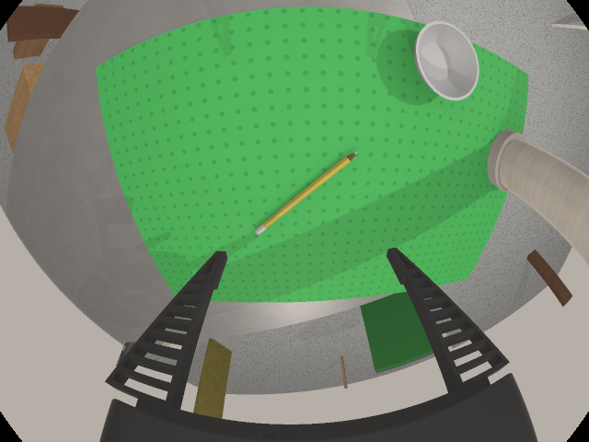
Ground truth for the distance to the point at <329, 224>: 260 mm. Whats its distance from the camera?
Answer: 260 mm
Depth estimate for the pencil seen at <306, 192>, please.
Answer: about 229 mm
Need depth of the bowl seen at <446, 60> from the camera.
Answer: about 145 mm
